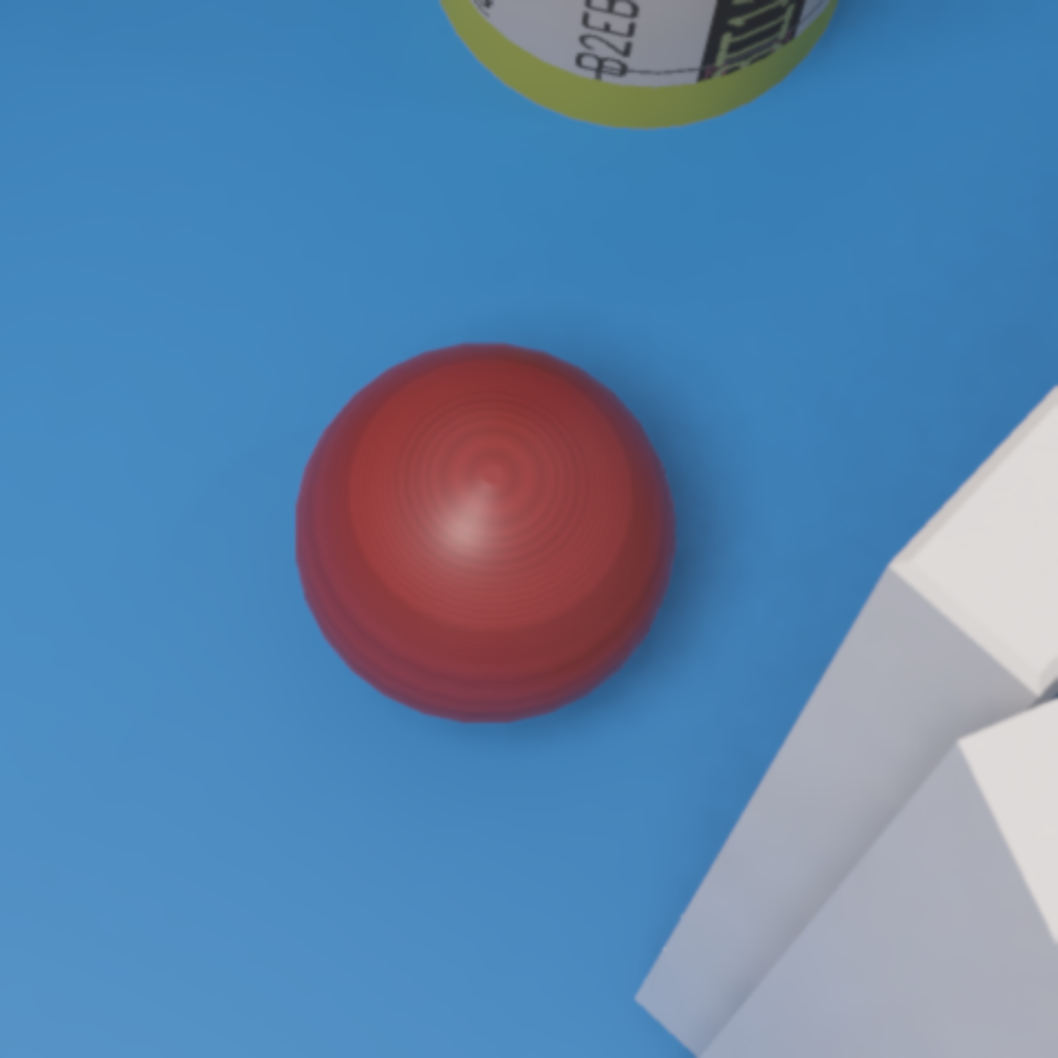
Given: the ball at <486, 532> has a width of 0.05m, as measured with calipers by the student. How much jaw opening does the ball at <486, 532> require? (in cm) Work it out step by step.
Real span ≈ 5.0 cm, as given
No estimate is needed, so the answer is 5.0 cm.
